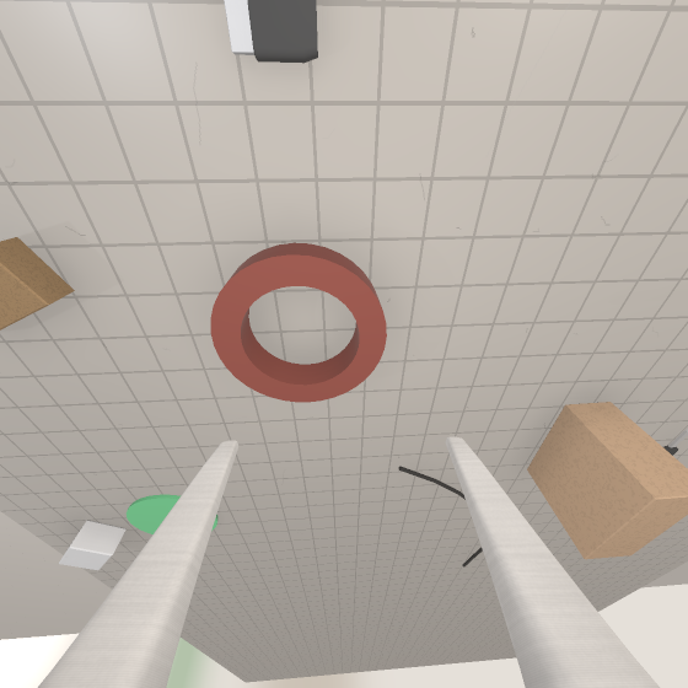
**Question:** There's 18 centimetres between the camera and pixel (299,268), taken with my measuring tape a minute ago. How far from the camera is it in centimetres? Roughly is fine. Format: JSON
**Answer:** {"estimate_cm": 18}

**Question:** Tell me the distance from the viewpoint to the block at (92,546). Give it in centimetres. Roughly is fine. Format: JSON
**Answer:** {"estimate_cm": 38}

